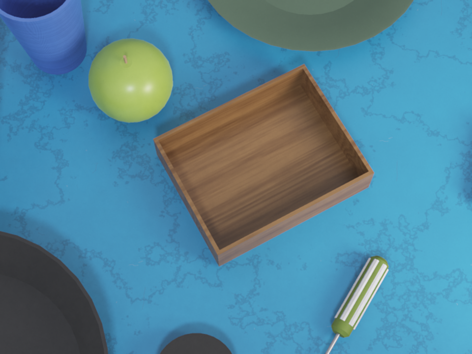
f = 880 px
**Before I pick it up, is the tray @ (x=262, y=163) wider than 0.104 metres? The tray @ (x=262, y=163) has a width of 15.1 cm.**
Yes

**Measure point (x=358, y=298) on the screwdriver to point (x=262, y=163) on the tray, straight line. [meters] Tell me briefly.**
Straight line: 0.146 metres.

